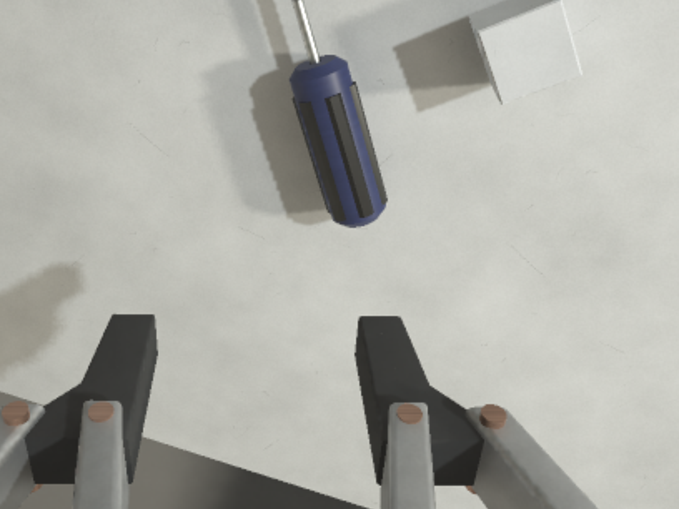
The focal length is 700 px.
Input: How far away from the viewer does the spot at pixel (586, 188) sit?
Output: That's 0.262 metres.
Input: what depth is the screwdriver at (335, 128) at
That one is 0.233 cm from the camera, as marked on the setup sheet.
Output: That 0.233 cm doesn't fit this picture. I'd estimate 0.233 metres.
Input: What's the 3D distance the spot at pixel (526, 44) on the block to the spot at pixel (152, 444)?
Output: Close to 1.134 metres.
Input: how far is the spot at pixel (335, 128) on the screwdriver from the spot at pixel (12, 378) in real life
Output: I'd say 0.207 metres.
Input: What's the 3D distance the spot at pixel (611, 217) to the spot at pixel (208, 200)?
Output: Approximately 0.151 metres.
